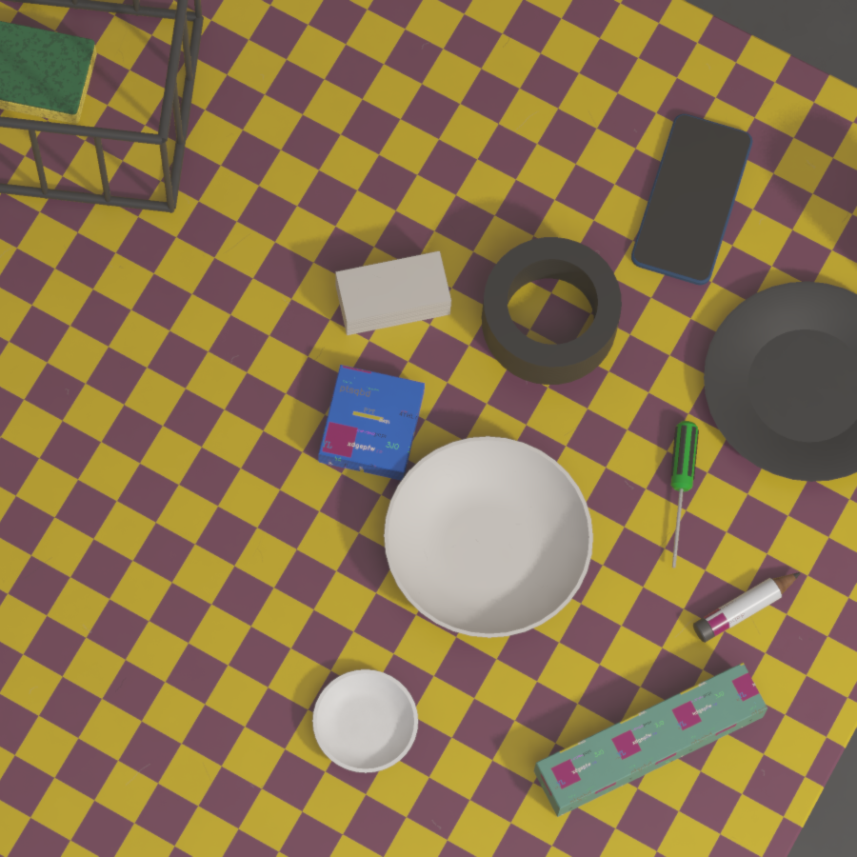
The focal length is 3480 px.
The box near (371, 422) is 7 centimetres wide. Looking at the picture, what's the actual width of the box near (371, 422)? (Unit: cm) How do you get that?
Physical span ≈ 7.0 cm (as stated)
There's nothing to calculate: the width is 7.0 cm.
